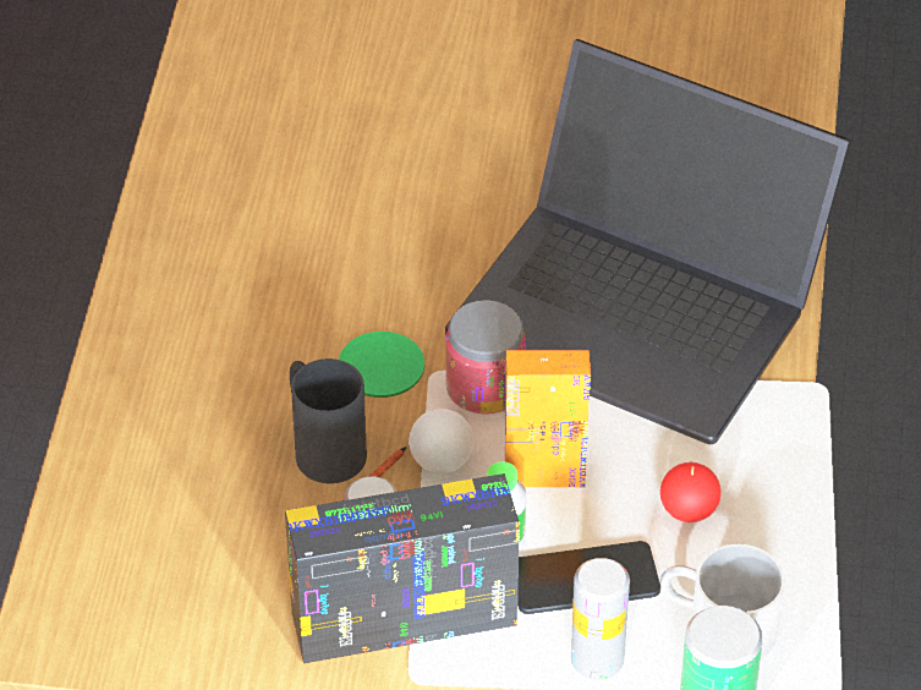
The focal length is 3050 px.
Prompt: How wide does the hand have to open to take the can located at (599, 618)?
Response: 5 cm

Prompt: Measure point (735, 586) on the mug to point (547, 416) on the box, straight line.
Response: 25 cm

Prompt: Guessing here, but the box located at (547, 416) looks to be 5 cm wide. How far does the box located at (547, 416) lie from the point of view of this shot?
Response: 307 cm

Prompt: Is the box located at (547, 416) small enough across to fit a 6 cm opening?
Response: No

